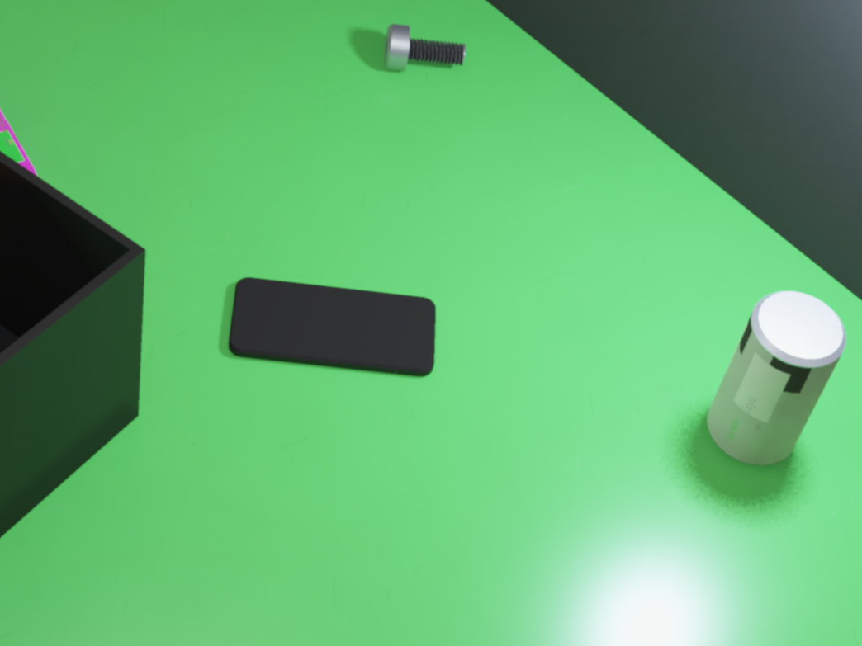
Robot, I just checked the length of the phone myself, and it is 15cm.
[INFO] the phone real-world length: 15cm.
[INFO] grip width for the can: 6.6cm.
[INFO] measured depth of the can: 122.5cm.
